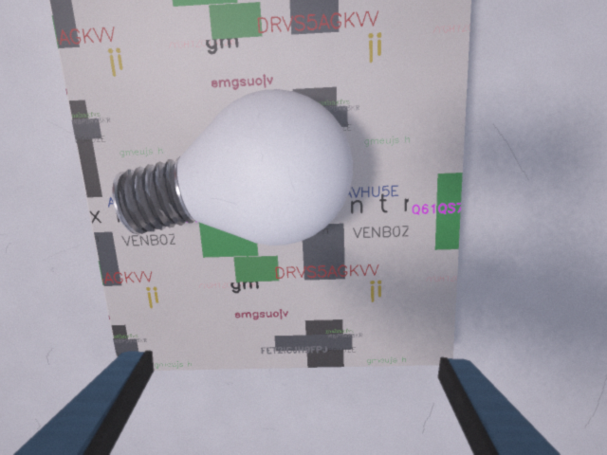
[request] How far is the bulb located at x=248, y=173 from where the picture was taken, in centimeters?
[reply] About 14.1 cm
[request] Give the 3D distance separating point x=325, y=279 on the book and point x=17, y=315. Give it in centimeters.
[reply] About 18.1 cm
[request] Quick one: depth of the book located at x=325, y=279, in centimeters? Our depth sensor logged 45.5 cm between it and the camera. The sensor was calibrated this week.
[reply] 45.5 cm
